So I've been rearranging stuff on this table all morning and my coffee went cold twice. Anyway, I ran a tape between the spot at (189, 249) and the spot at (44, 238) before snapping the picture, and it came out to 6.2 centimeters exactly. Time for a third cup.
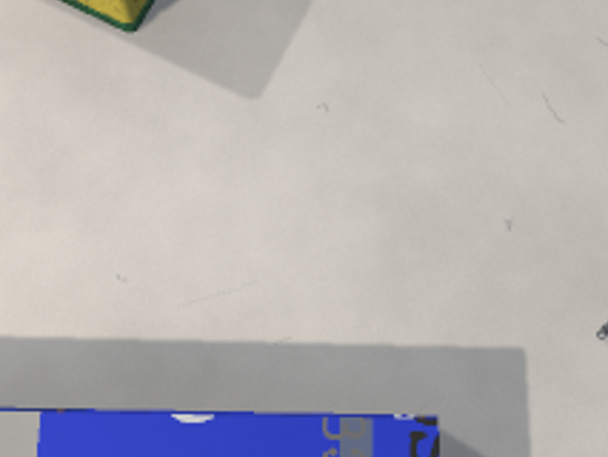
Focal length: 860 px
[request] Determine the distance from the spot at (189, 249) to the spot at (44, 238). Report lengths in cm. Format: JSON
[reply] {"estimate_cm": 6.2}
